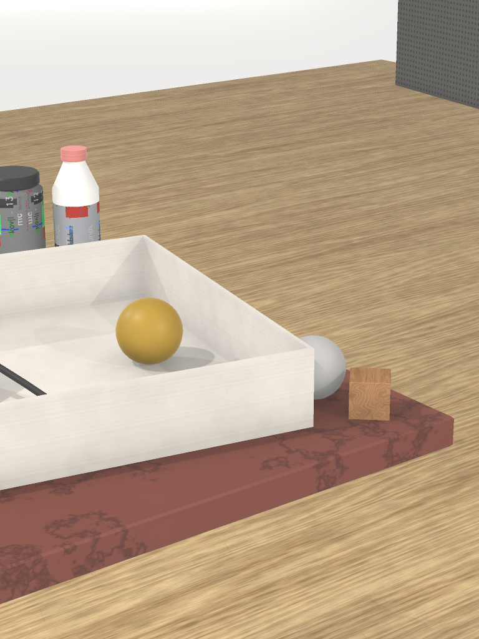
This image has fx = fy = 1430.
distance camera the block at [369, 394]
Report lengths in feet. about 4.2 ft
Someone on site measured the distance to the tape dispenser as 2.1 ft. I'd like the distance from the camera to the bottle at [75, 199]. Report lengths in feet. about 5.4 ft
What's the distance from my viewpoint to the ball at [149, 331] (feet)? about 4.6 ft
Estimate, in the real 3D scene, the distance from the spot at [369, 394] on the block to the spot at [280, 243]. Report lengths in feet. about 10.2 ft
